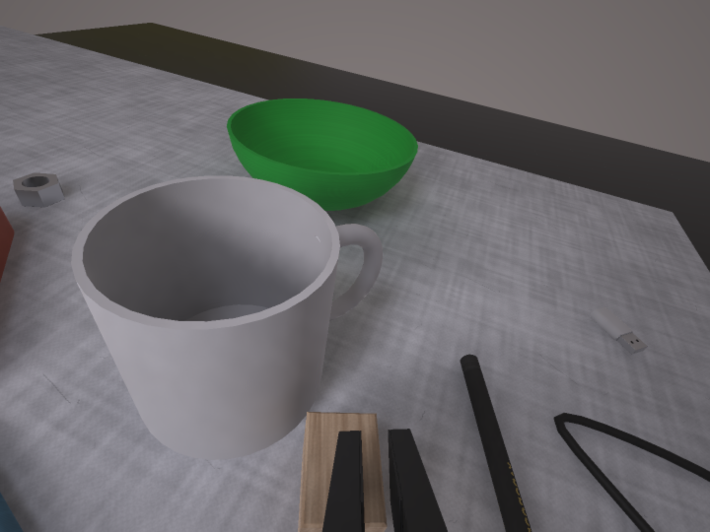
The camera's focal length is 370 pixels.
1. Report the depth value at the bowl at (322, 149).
It's 379 millimeters away.
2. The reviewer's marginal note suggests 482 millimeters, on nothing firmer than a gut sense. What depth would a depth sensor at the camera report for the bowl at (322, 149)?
That's 379 millimeters.
